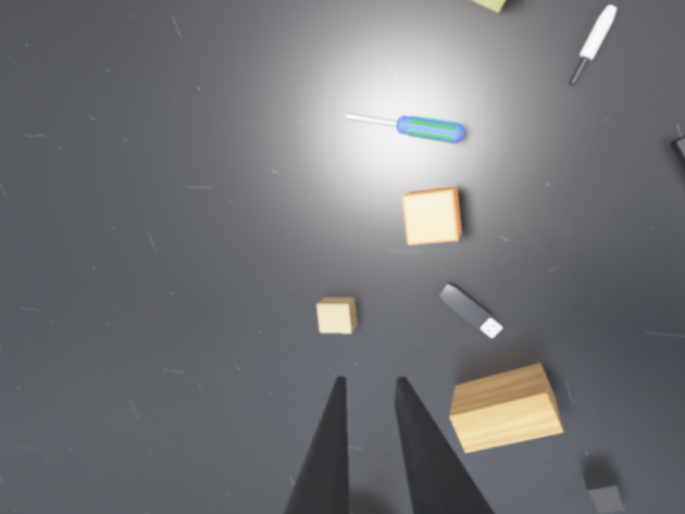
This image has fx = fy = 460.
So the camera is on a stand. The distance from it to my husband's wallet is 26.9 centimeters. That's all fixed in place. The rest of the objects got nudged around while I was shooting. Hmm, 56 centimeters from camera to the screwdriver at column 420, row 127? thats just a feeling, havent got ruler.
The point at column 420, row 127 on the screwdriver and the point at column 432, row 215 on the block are 6.6 centimeters apart.
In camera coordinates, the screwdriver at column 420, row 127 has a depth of 33.4 centimeters.
